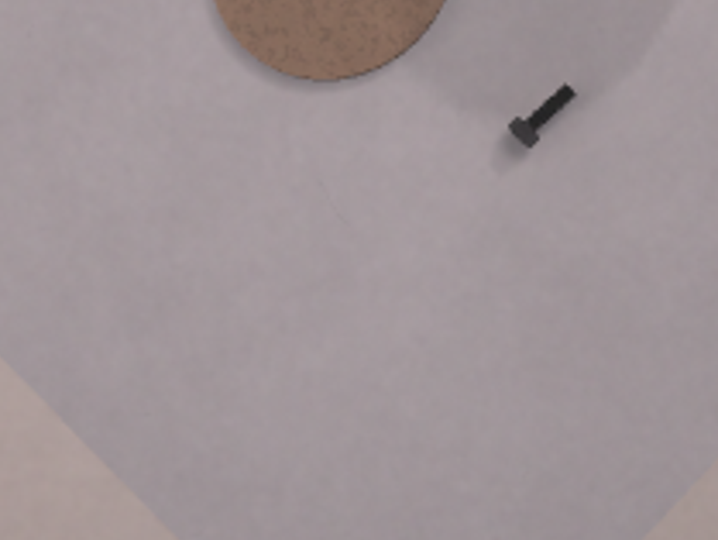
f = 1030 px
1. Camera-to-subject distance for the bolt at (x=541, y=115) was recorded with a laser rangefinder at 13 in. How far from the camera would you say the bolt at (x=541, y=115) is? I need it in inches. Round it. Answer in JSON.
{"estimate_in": 13}
